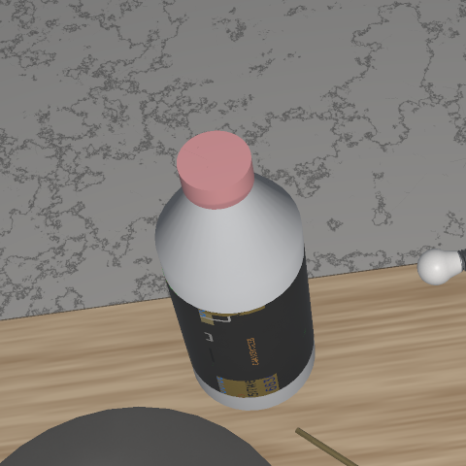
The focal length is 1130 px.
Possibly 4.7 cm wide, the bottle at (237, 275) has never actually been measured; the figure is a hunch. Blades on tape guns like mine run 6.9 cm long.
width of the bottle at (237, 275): 6.1 cm
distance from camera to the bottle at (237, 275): 47.3 cm
